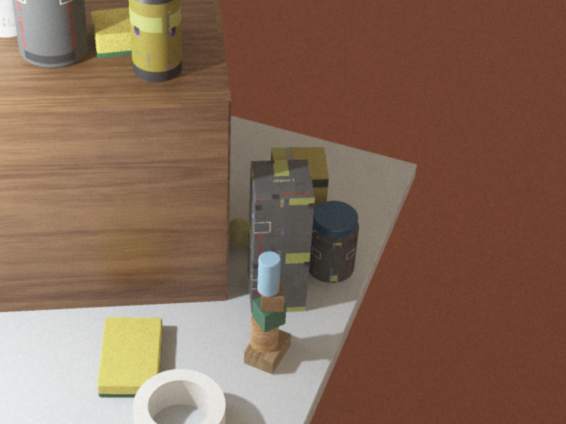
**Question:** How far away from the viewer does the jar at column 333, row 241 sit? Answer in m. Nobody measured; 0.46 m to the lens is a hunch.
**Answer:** 1.55 m

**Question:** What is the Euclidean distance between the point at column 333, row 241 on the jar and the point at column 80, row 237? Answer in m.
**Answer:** 0.33 m

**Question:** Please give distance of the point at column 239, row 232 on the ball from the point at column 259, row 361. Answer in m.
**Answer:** 0.22 m

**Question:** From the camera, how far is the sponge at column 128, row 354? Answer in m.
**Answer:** 1.47 m

